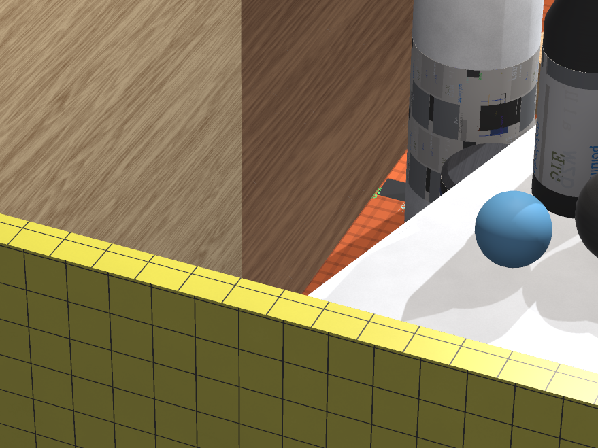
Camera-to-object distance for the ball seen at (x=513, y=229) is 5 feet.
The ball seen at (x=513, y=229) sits 5 feet from the camera.
